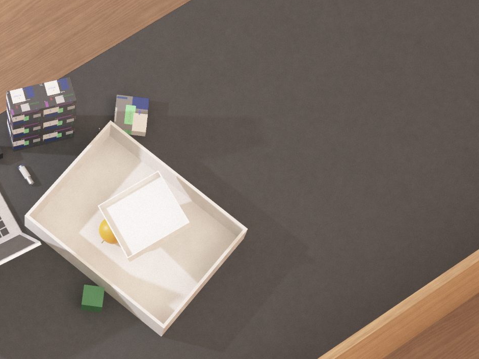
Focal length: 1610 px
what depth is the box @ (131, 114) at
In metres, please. 3.74 m
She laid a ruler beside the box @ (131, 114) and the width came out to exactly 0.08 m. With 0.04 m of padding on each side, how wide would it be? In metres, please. 0.16 m
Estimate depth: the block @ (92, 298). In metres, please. 3.78 m
